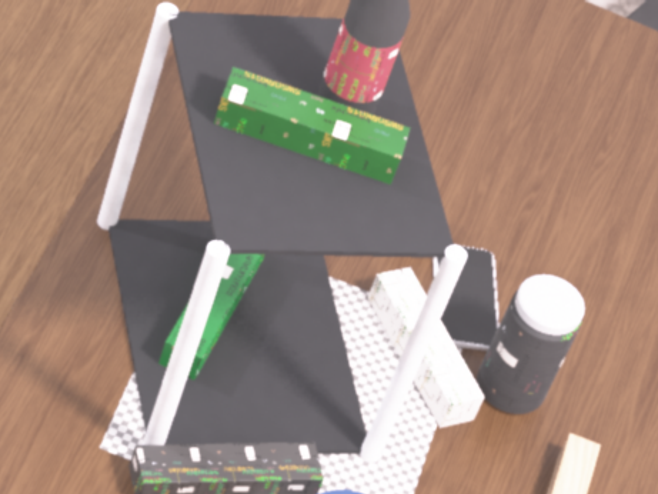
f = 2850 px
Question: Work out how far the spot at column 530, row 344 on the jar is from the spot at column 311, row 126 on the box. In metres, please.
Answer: Straight line: 0.39 m.

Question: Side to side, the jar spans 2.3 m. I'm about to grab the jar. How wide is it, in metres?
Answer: 2.3 m can't be right. It looks like about 0.08 m.

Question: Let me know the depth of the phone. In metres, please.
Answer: 3.15 m.

